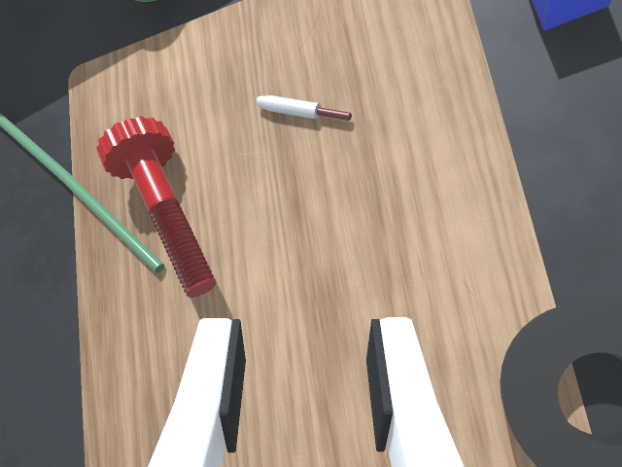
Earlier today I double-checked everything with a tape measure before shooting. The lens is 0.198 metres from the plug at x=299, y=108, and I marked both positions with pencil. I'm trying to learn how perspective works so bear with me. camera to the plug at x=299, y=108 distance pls That's 0.198 metres.
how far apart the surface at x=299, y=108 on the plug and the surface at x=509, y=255 0.097 metres
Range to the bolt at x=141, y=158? It's 0.201 metres away.
